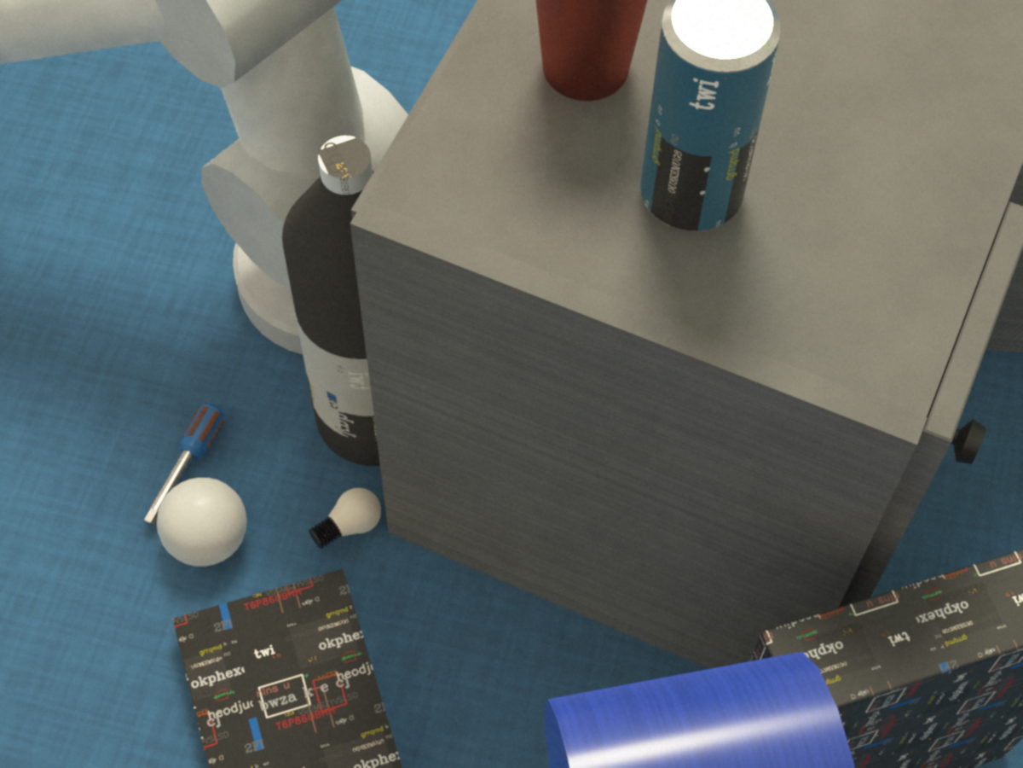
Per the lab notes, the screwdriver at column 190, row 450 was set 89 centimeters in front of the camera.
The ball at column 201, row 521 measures 4.3 centimeters across.
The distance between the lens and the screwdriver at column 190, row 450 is 89 centimeters.
